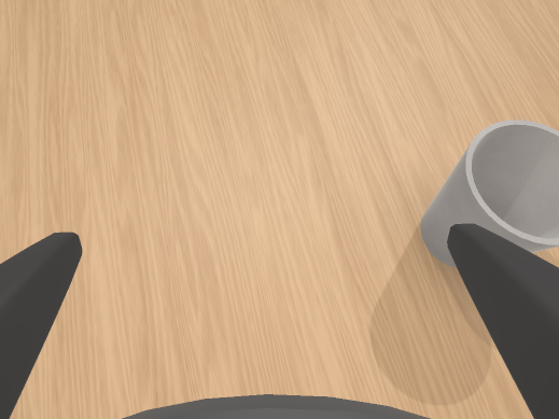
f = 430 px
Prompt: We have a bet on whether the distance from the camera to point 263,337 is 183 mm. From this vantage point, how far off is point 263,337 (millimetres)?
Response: ~255 mm

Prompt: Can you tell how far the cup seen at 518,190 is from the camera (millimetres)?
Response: ~263 mm

